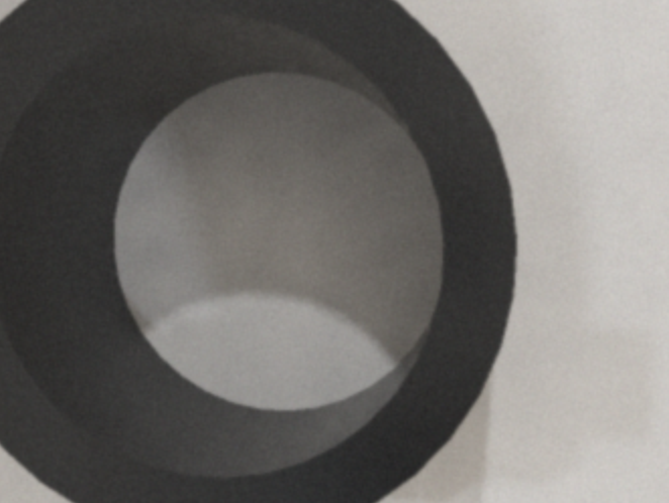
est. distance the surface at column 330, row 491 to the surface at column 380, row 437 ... 13 mm
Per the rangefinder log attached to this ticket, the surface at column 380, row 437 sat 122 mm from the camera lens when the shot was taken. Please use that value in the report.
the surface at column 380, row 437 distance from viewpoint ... 122 mm
